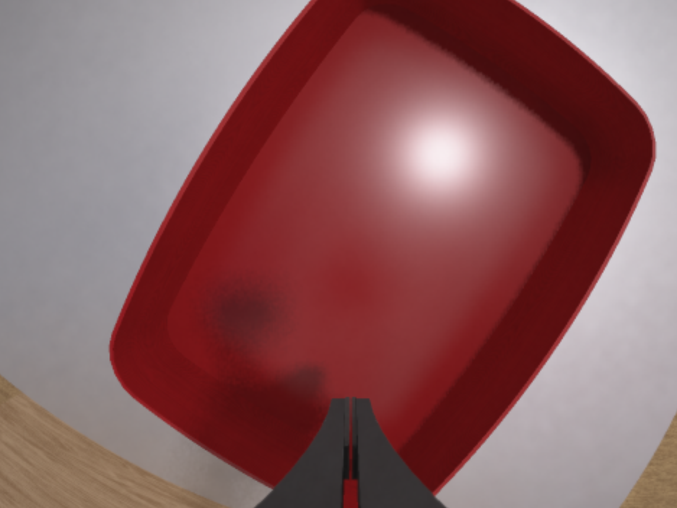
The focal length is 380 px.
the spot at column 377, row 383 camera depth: 0.26 m
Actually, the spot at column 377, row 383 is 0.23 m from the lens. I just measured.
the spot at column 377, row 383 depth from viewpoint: 0.23 m
